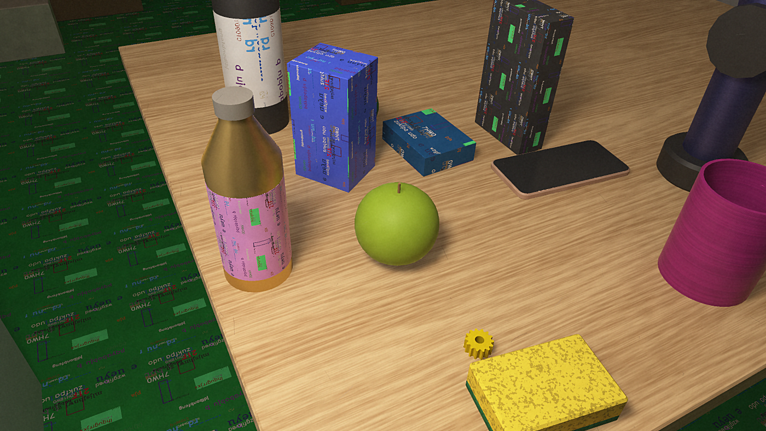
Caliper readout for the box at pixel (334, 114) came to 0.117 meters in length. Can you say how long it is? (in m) 0.117 meters.
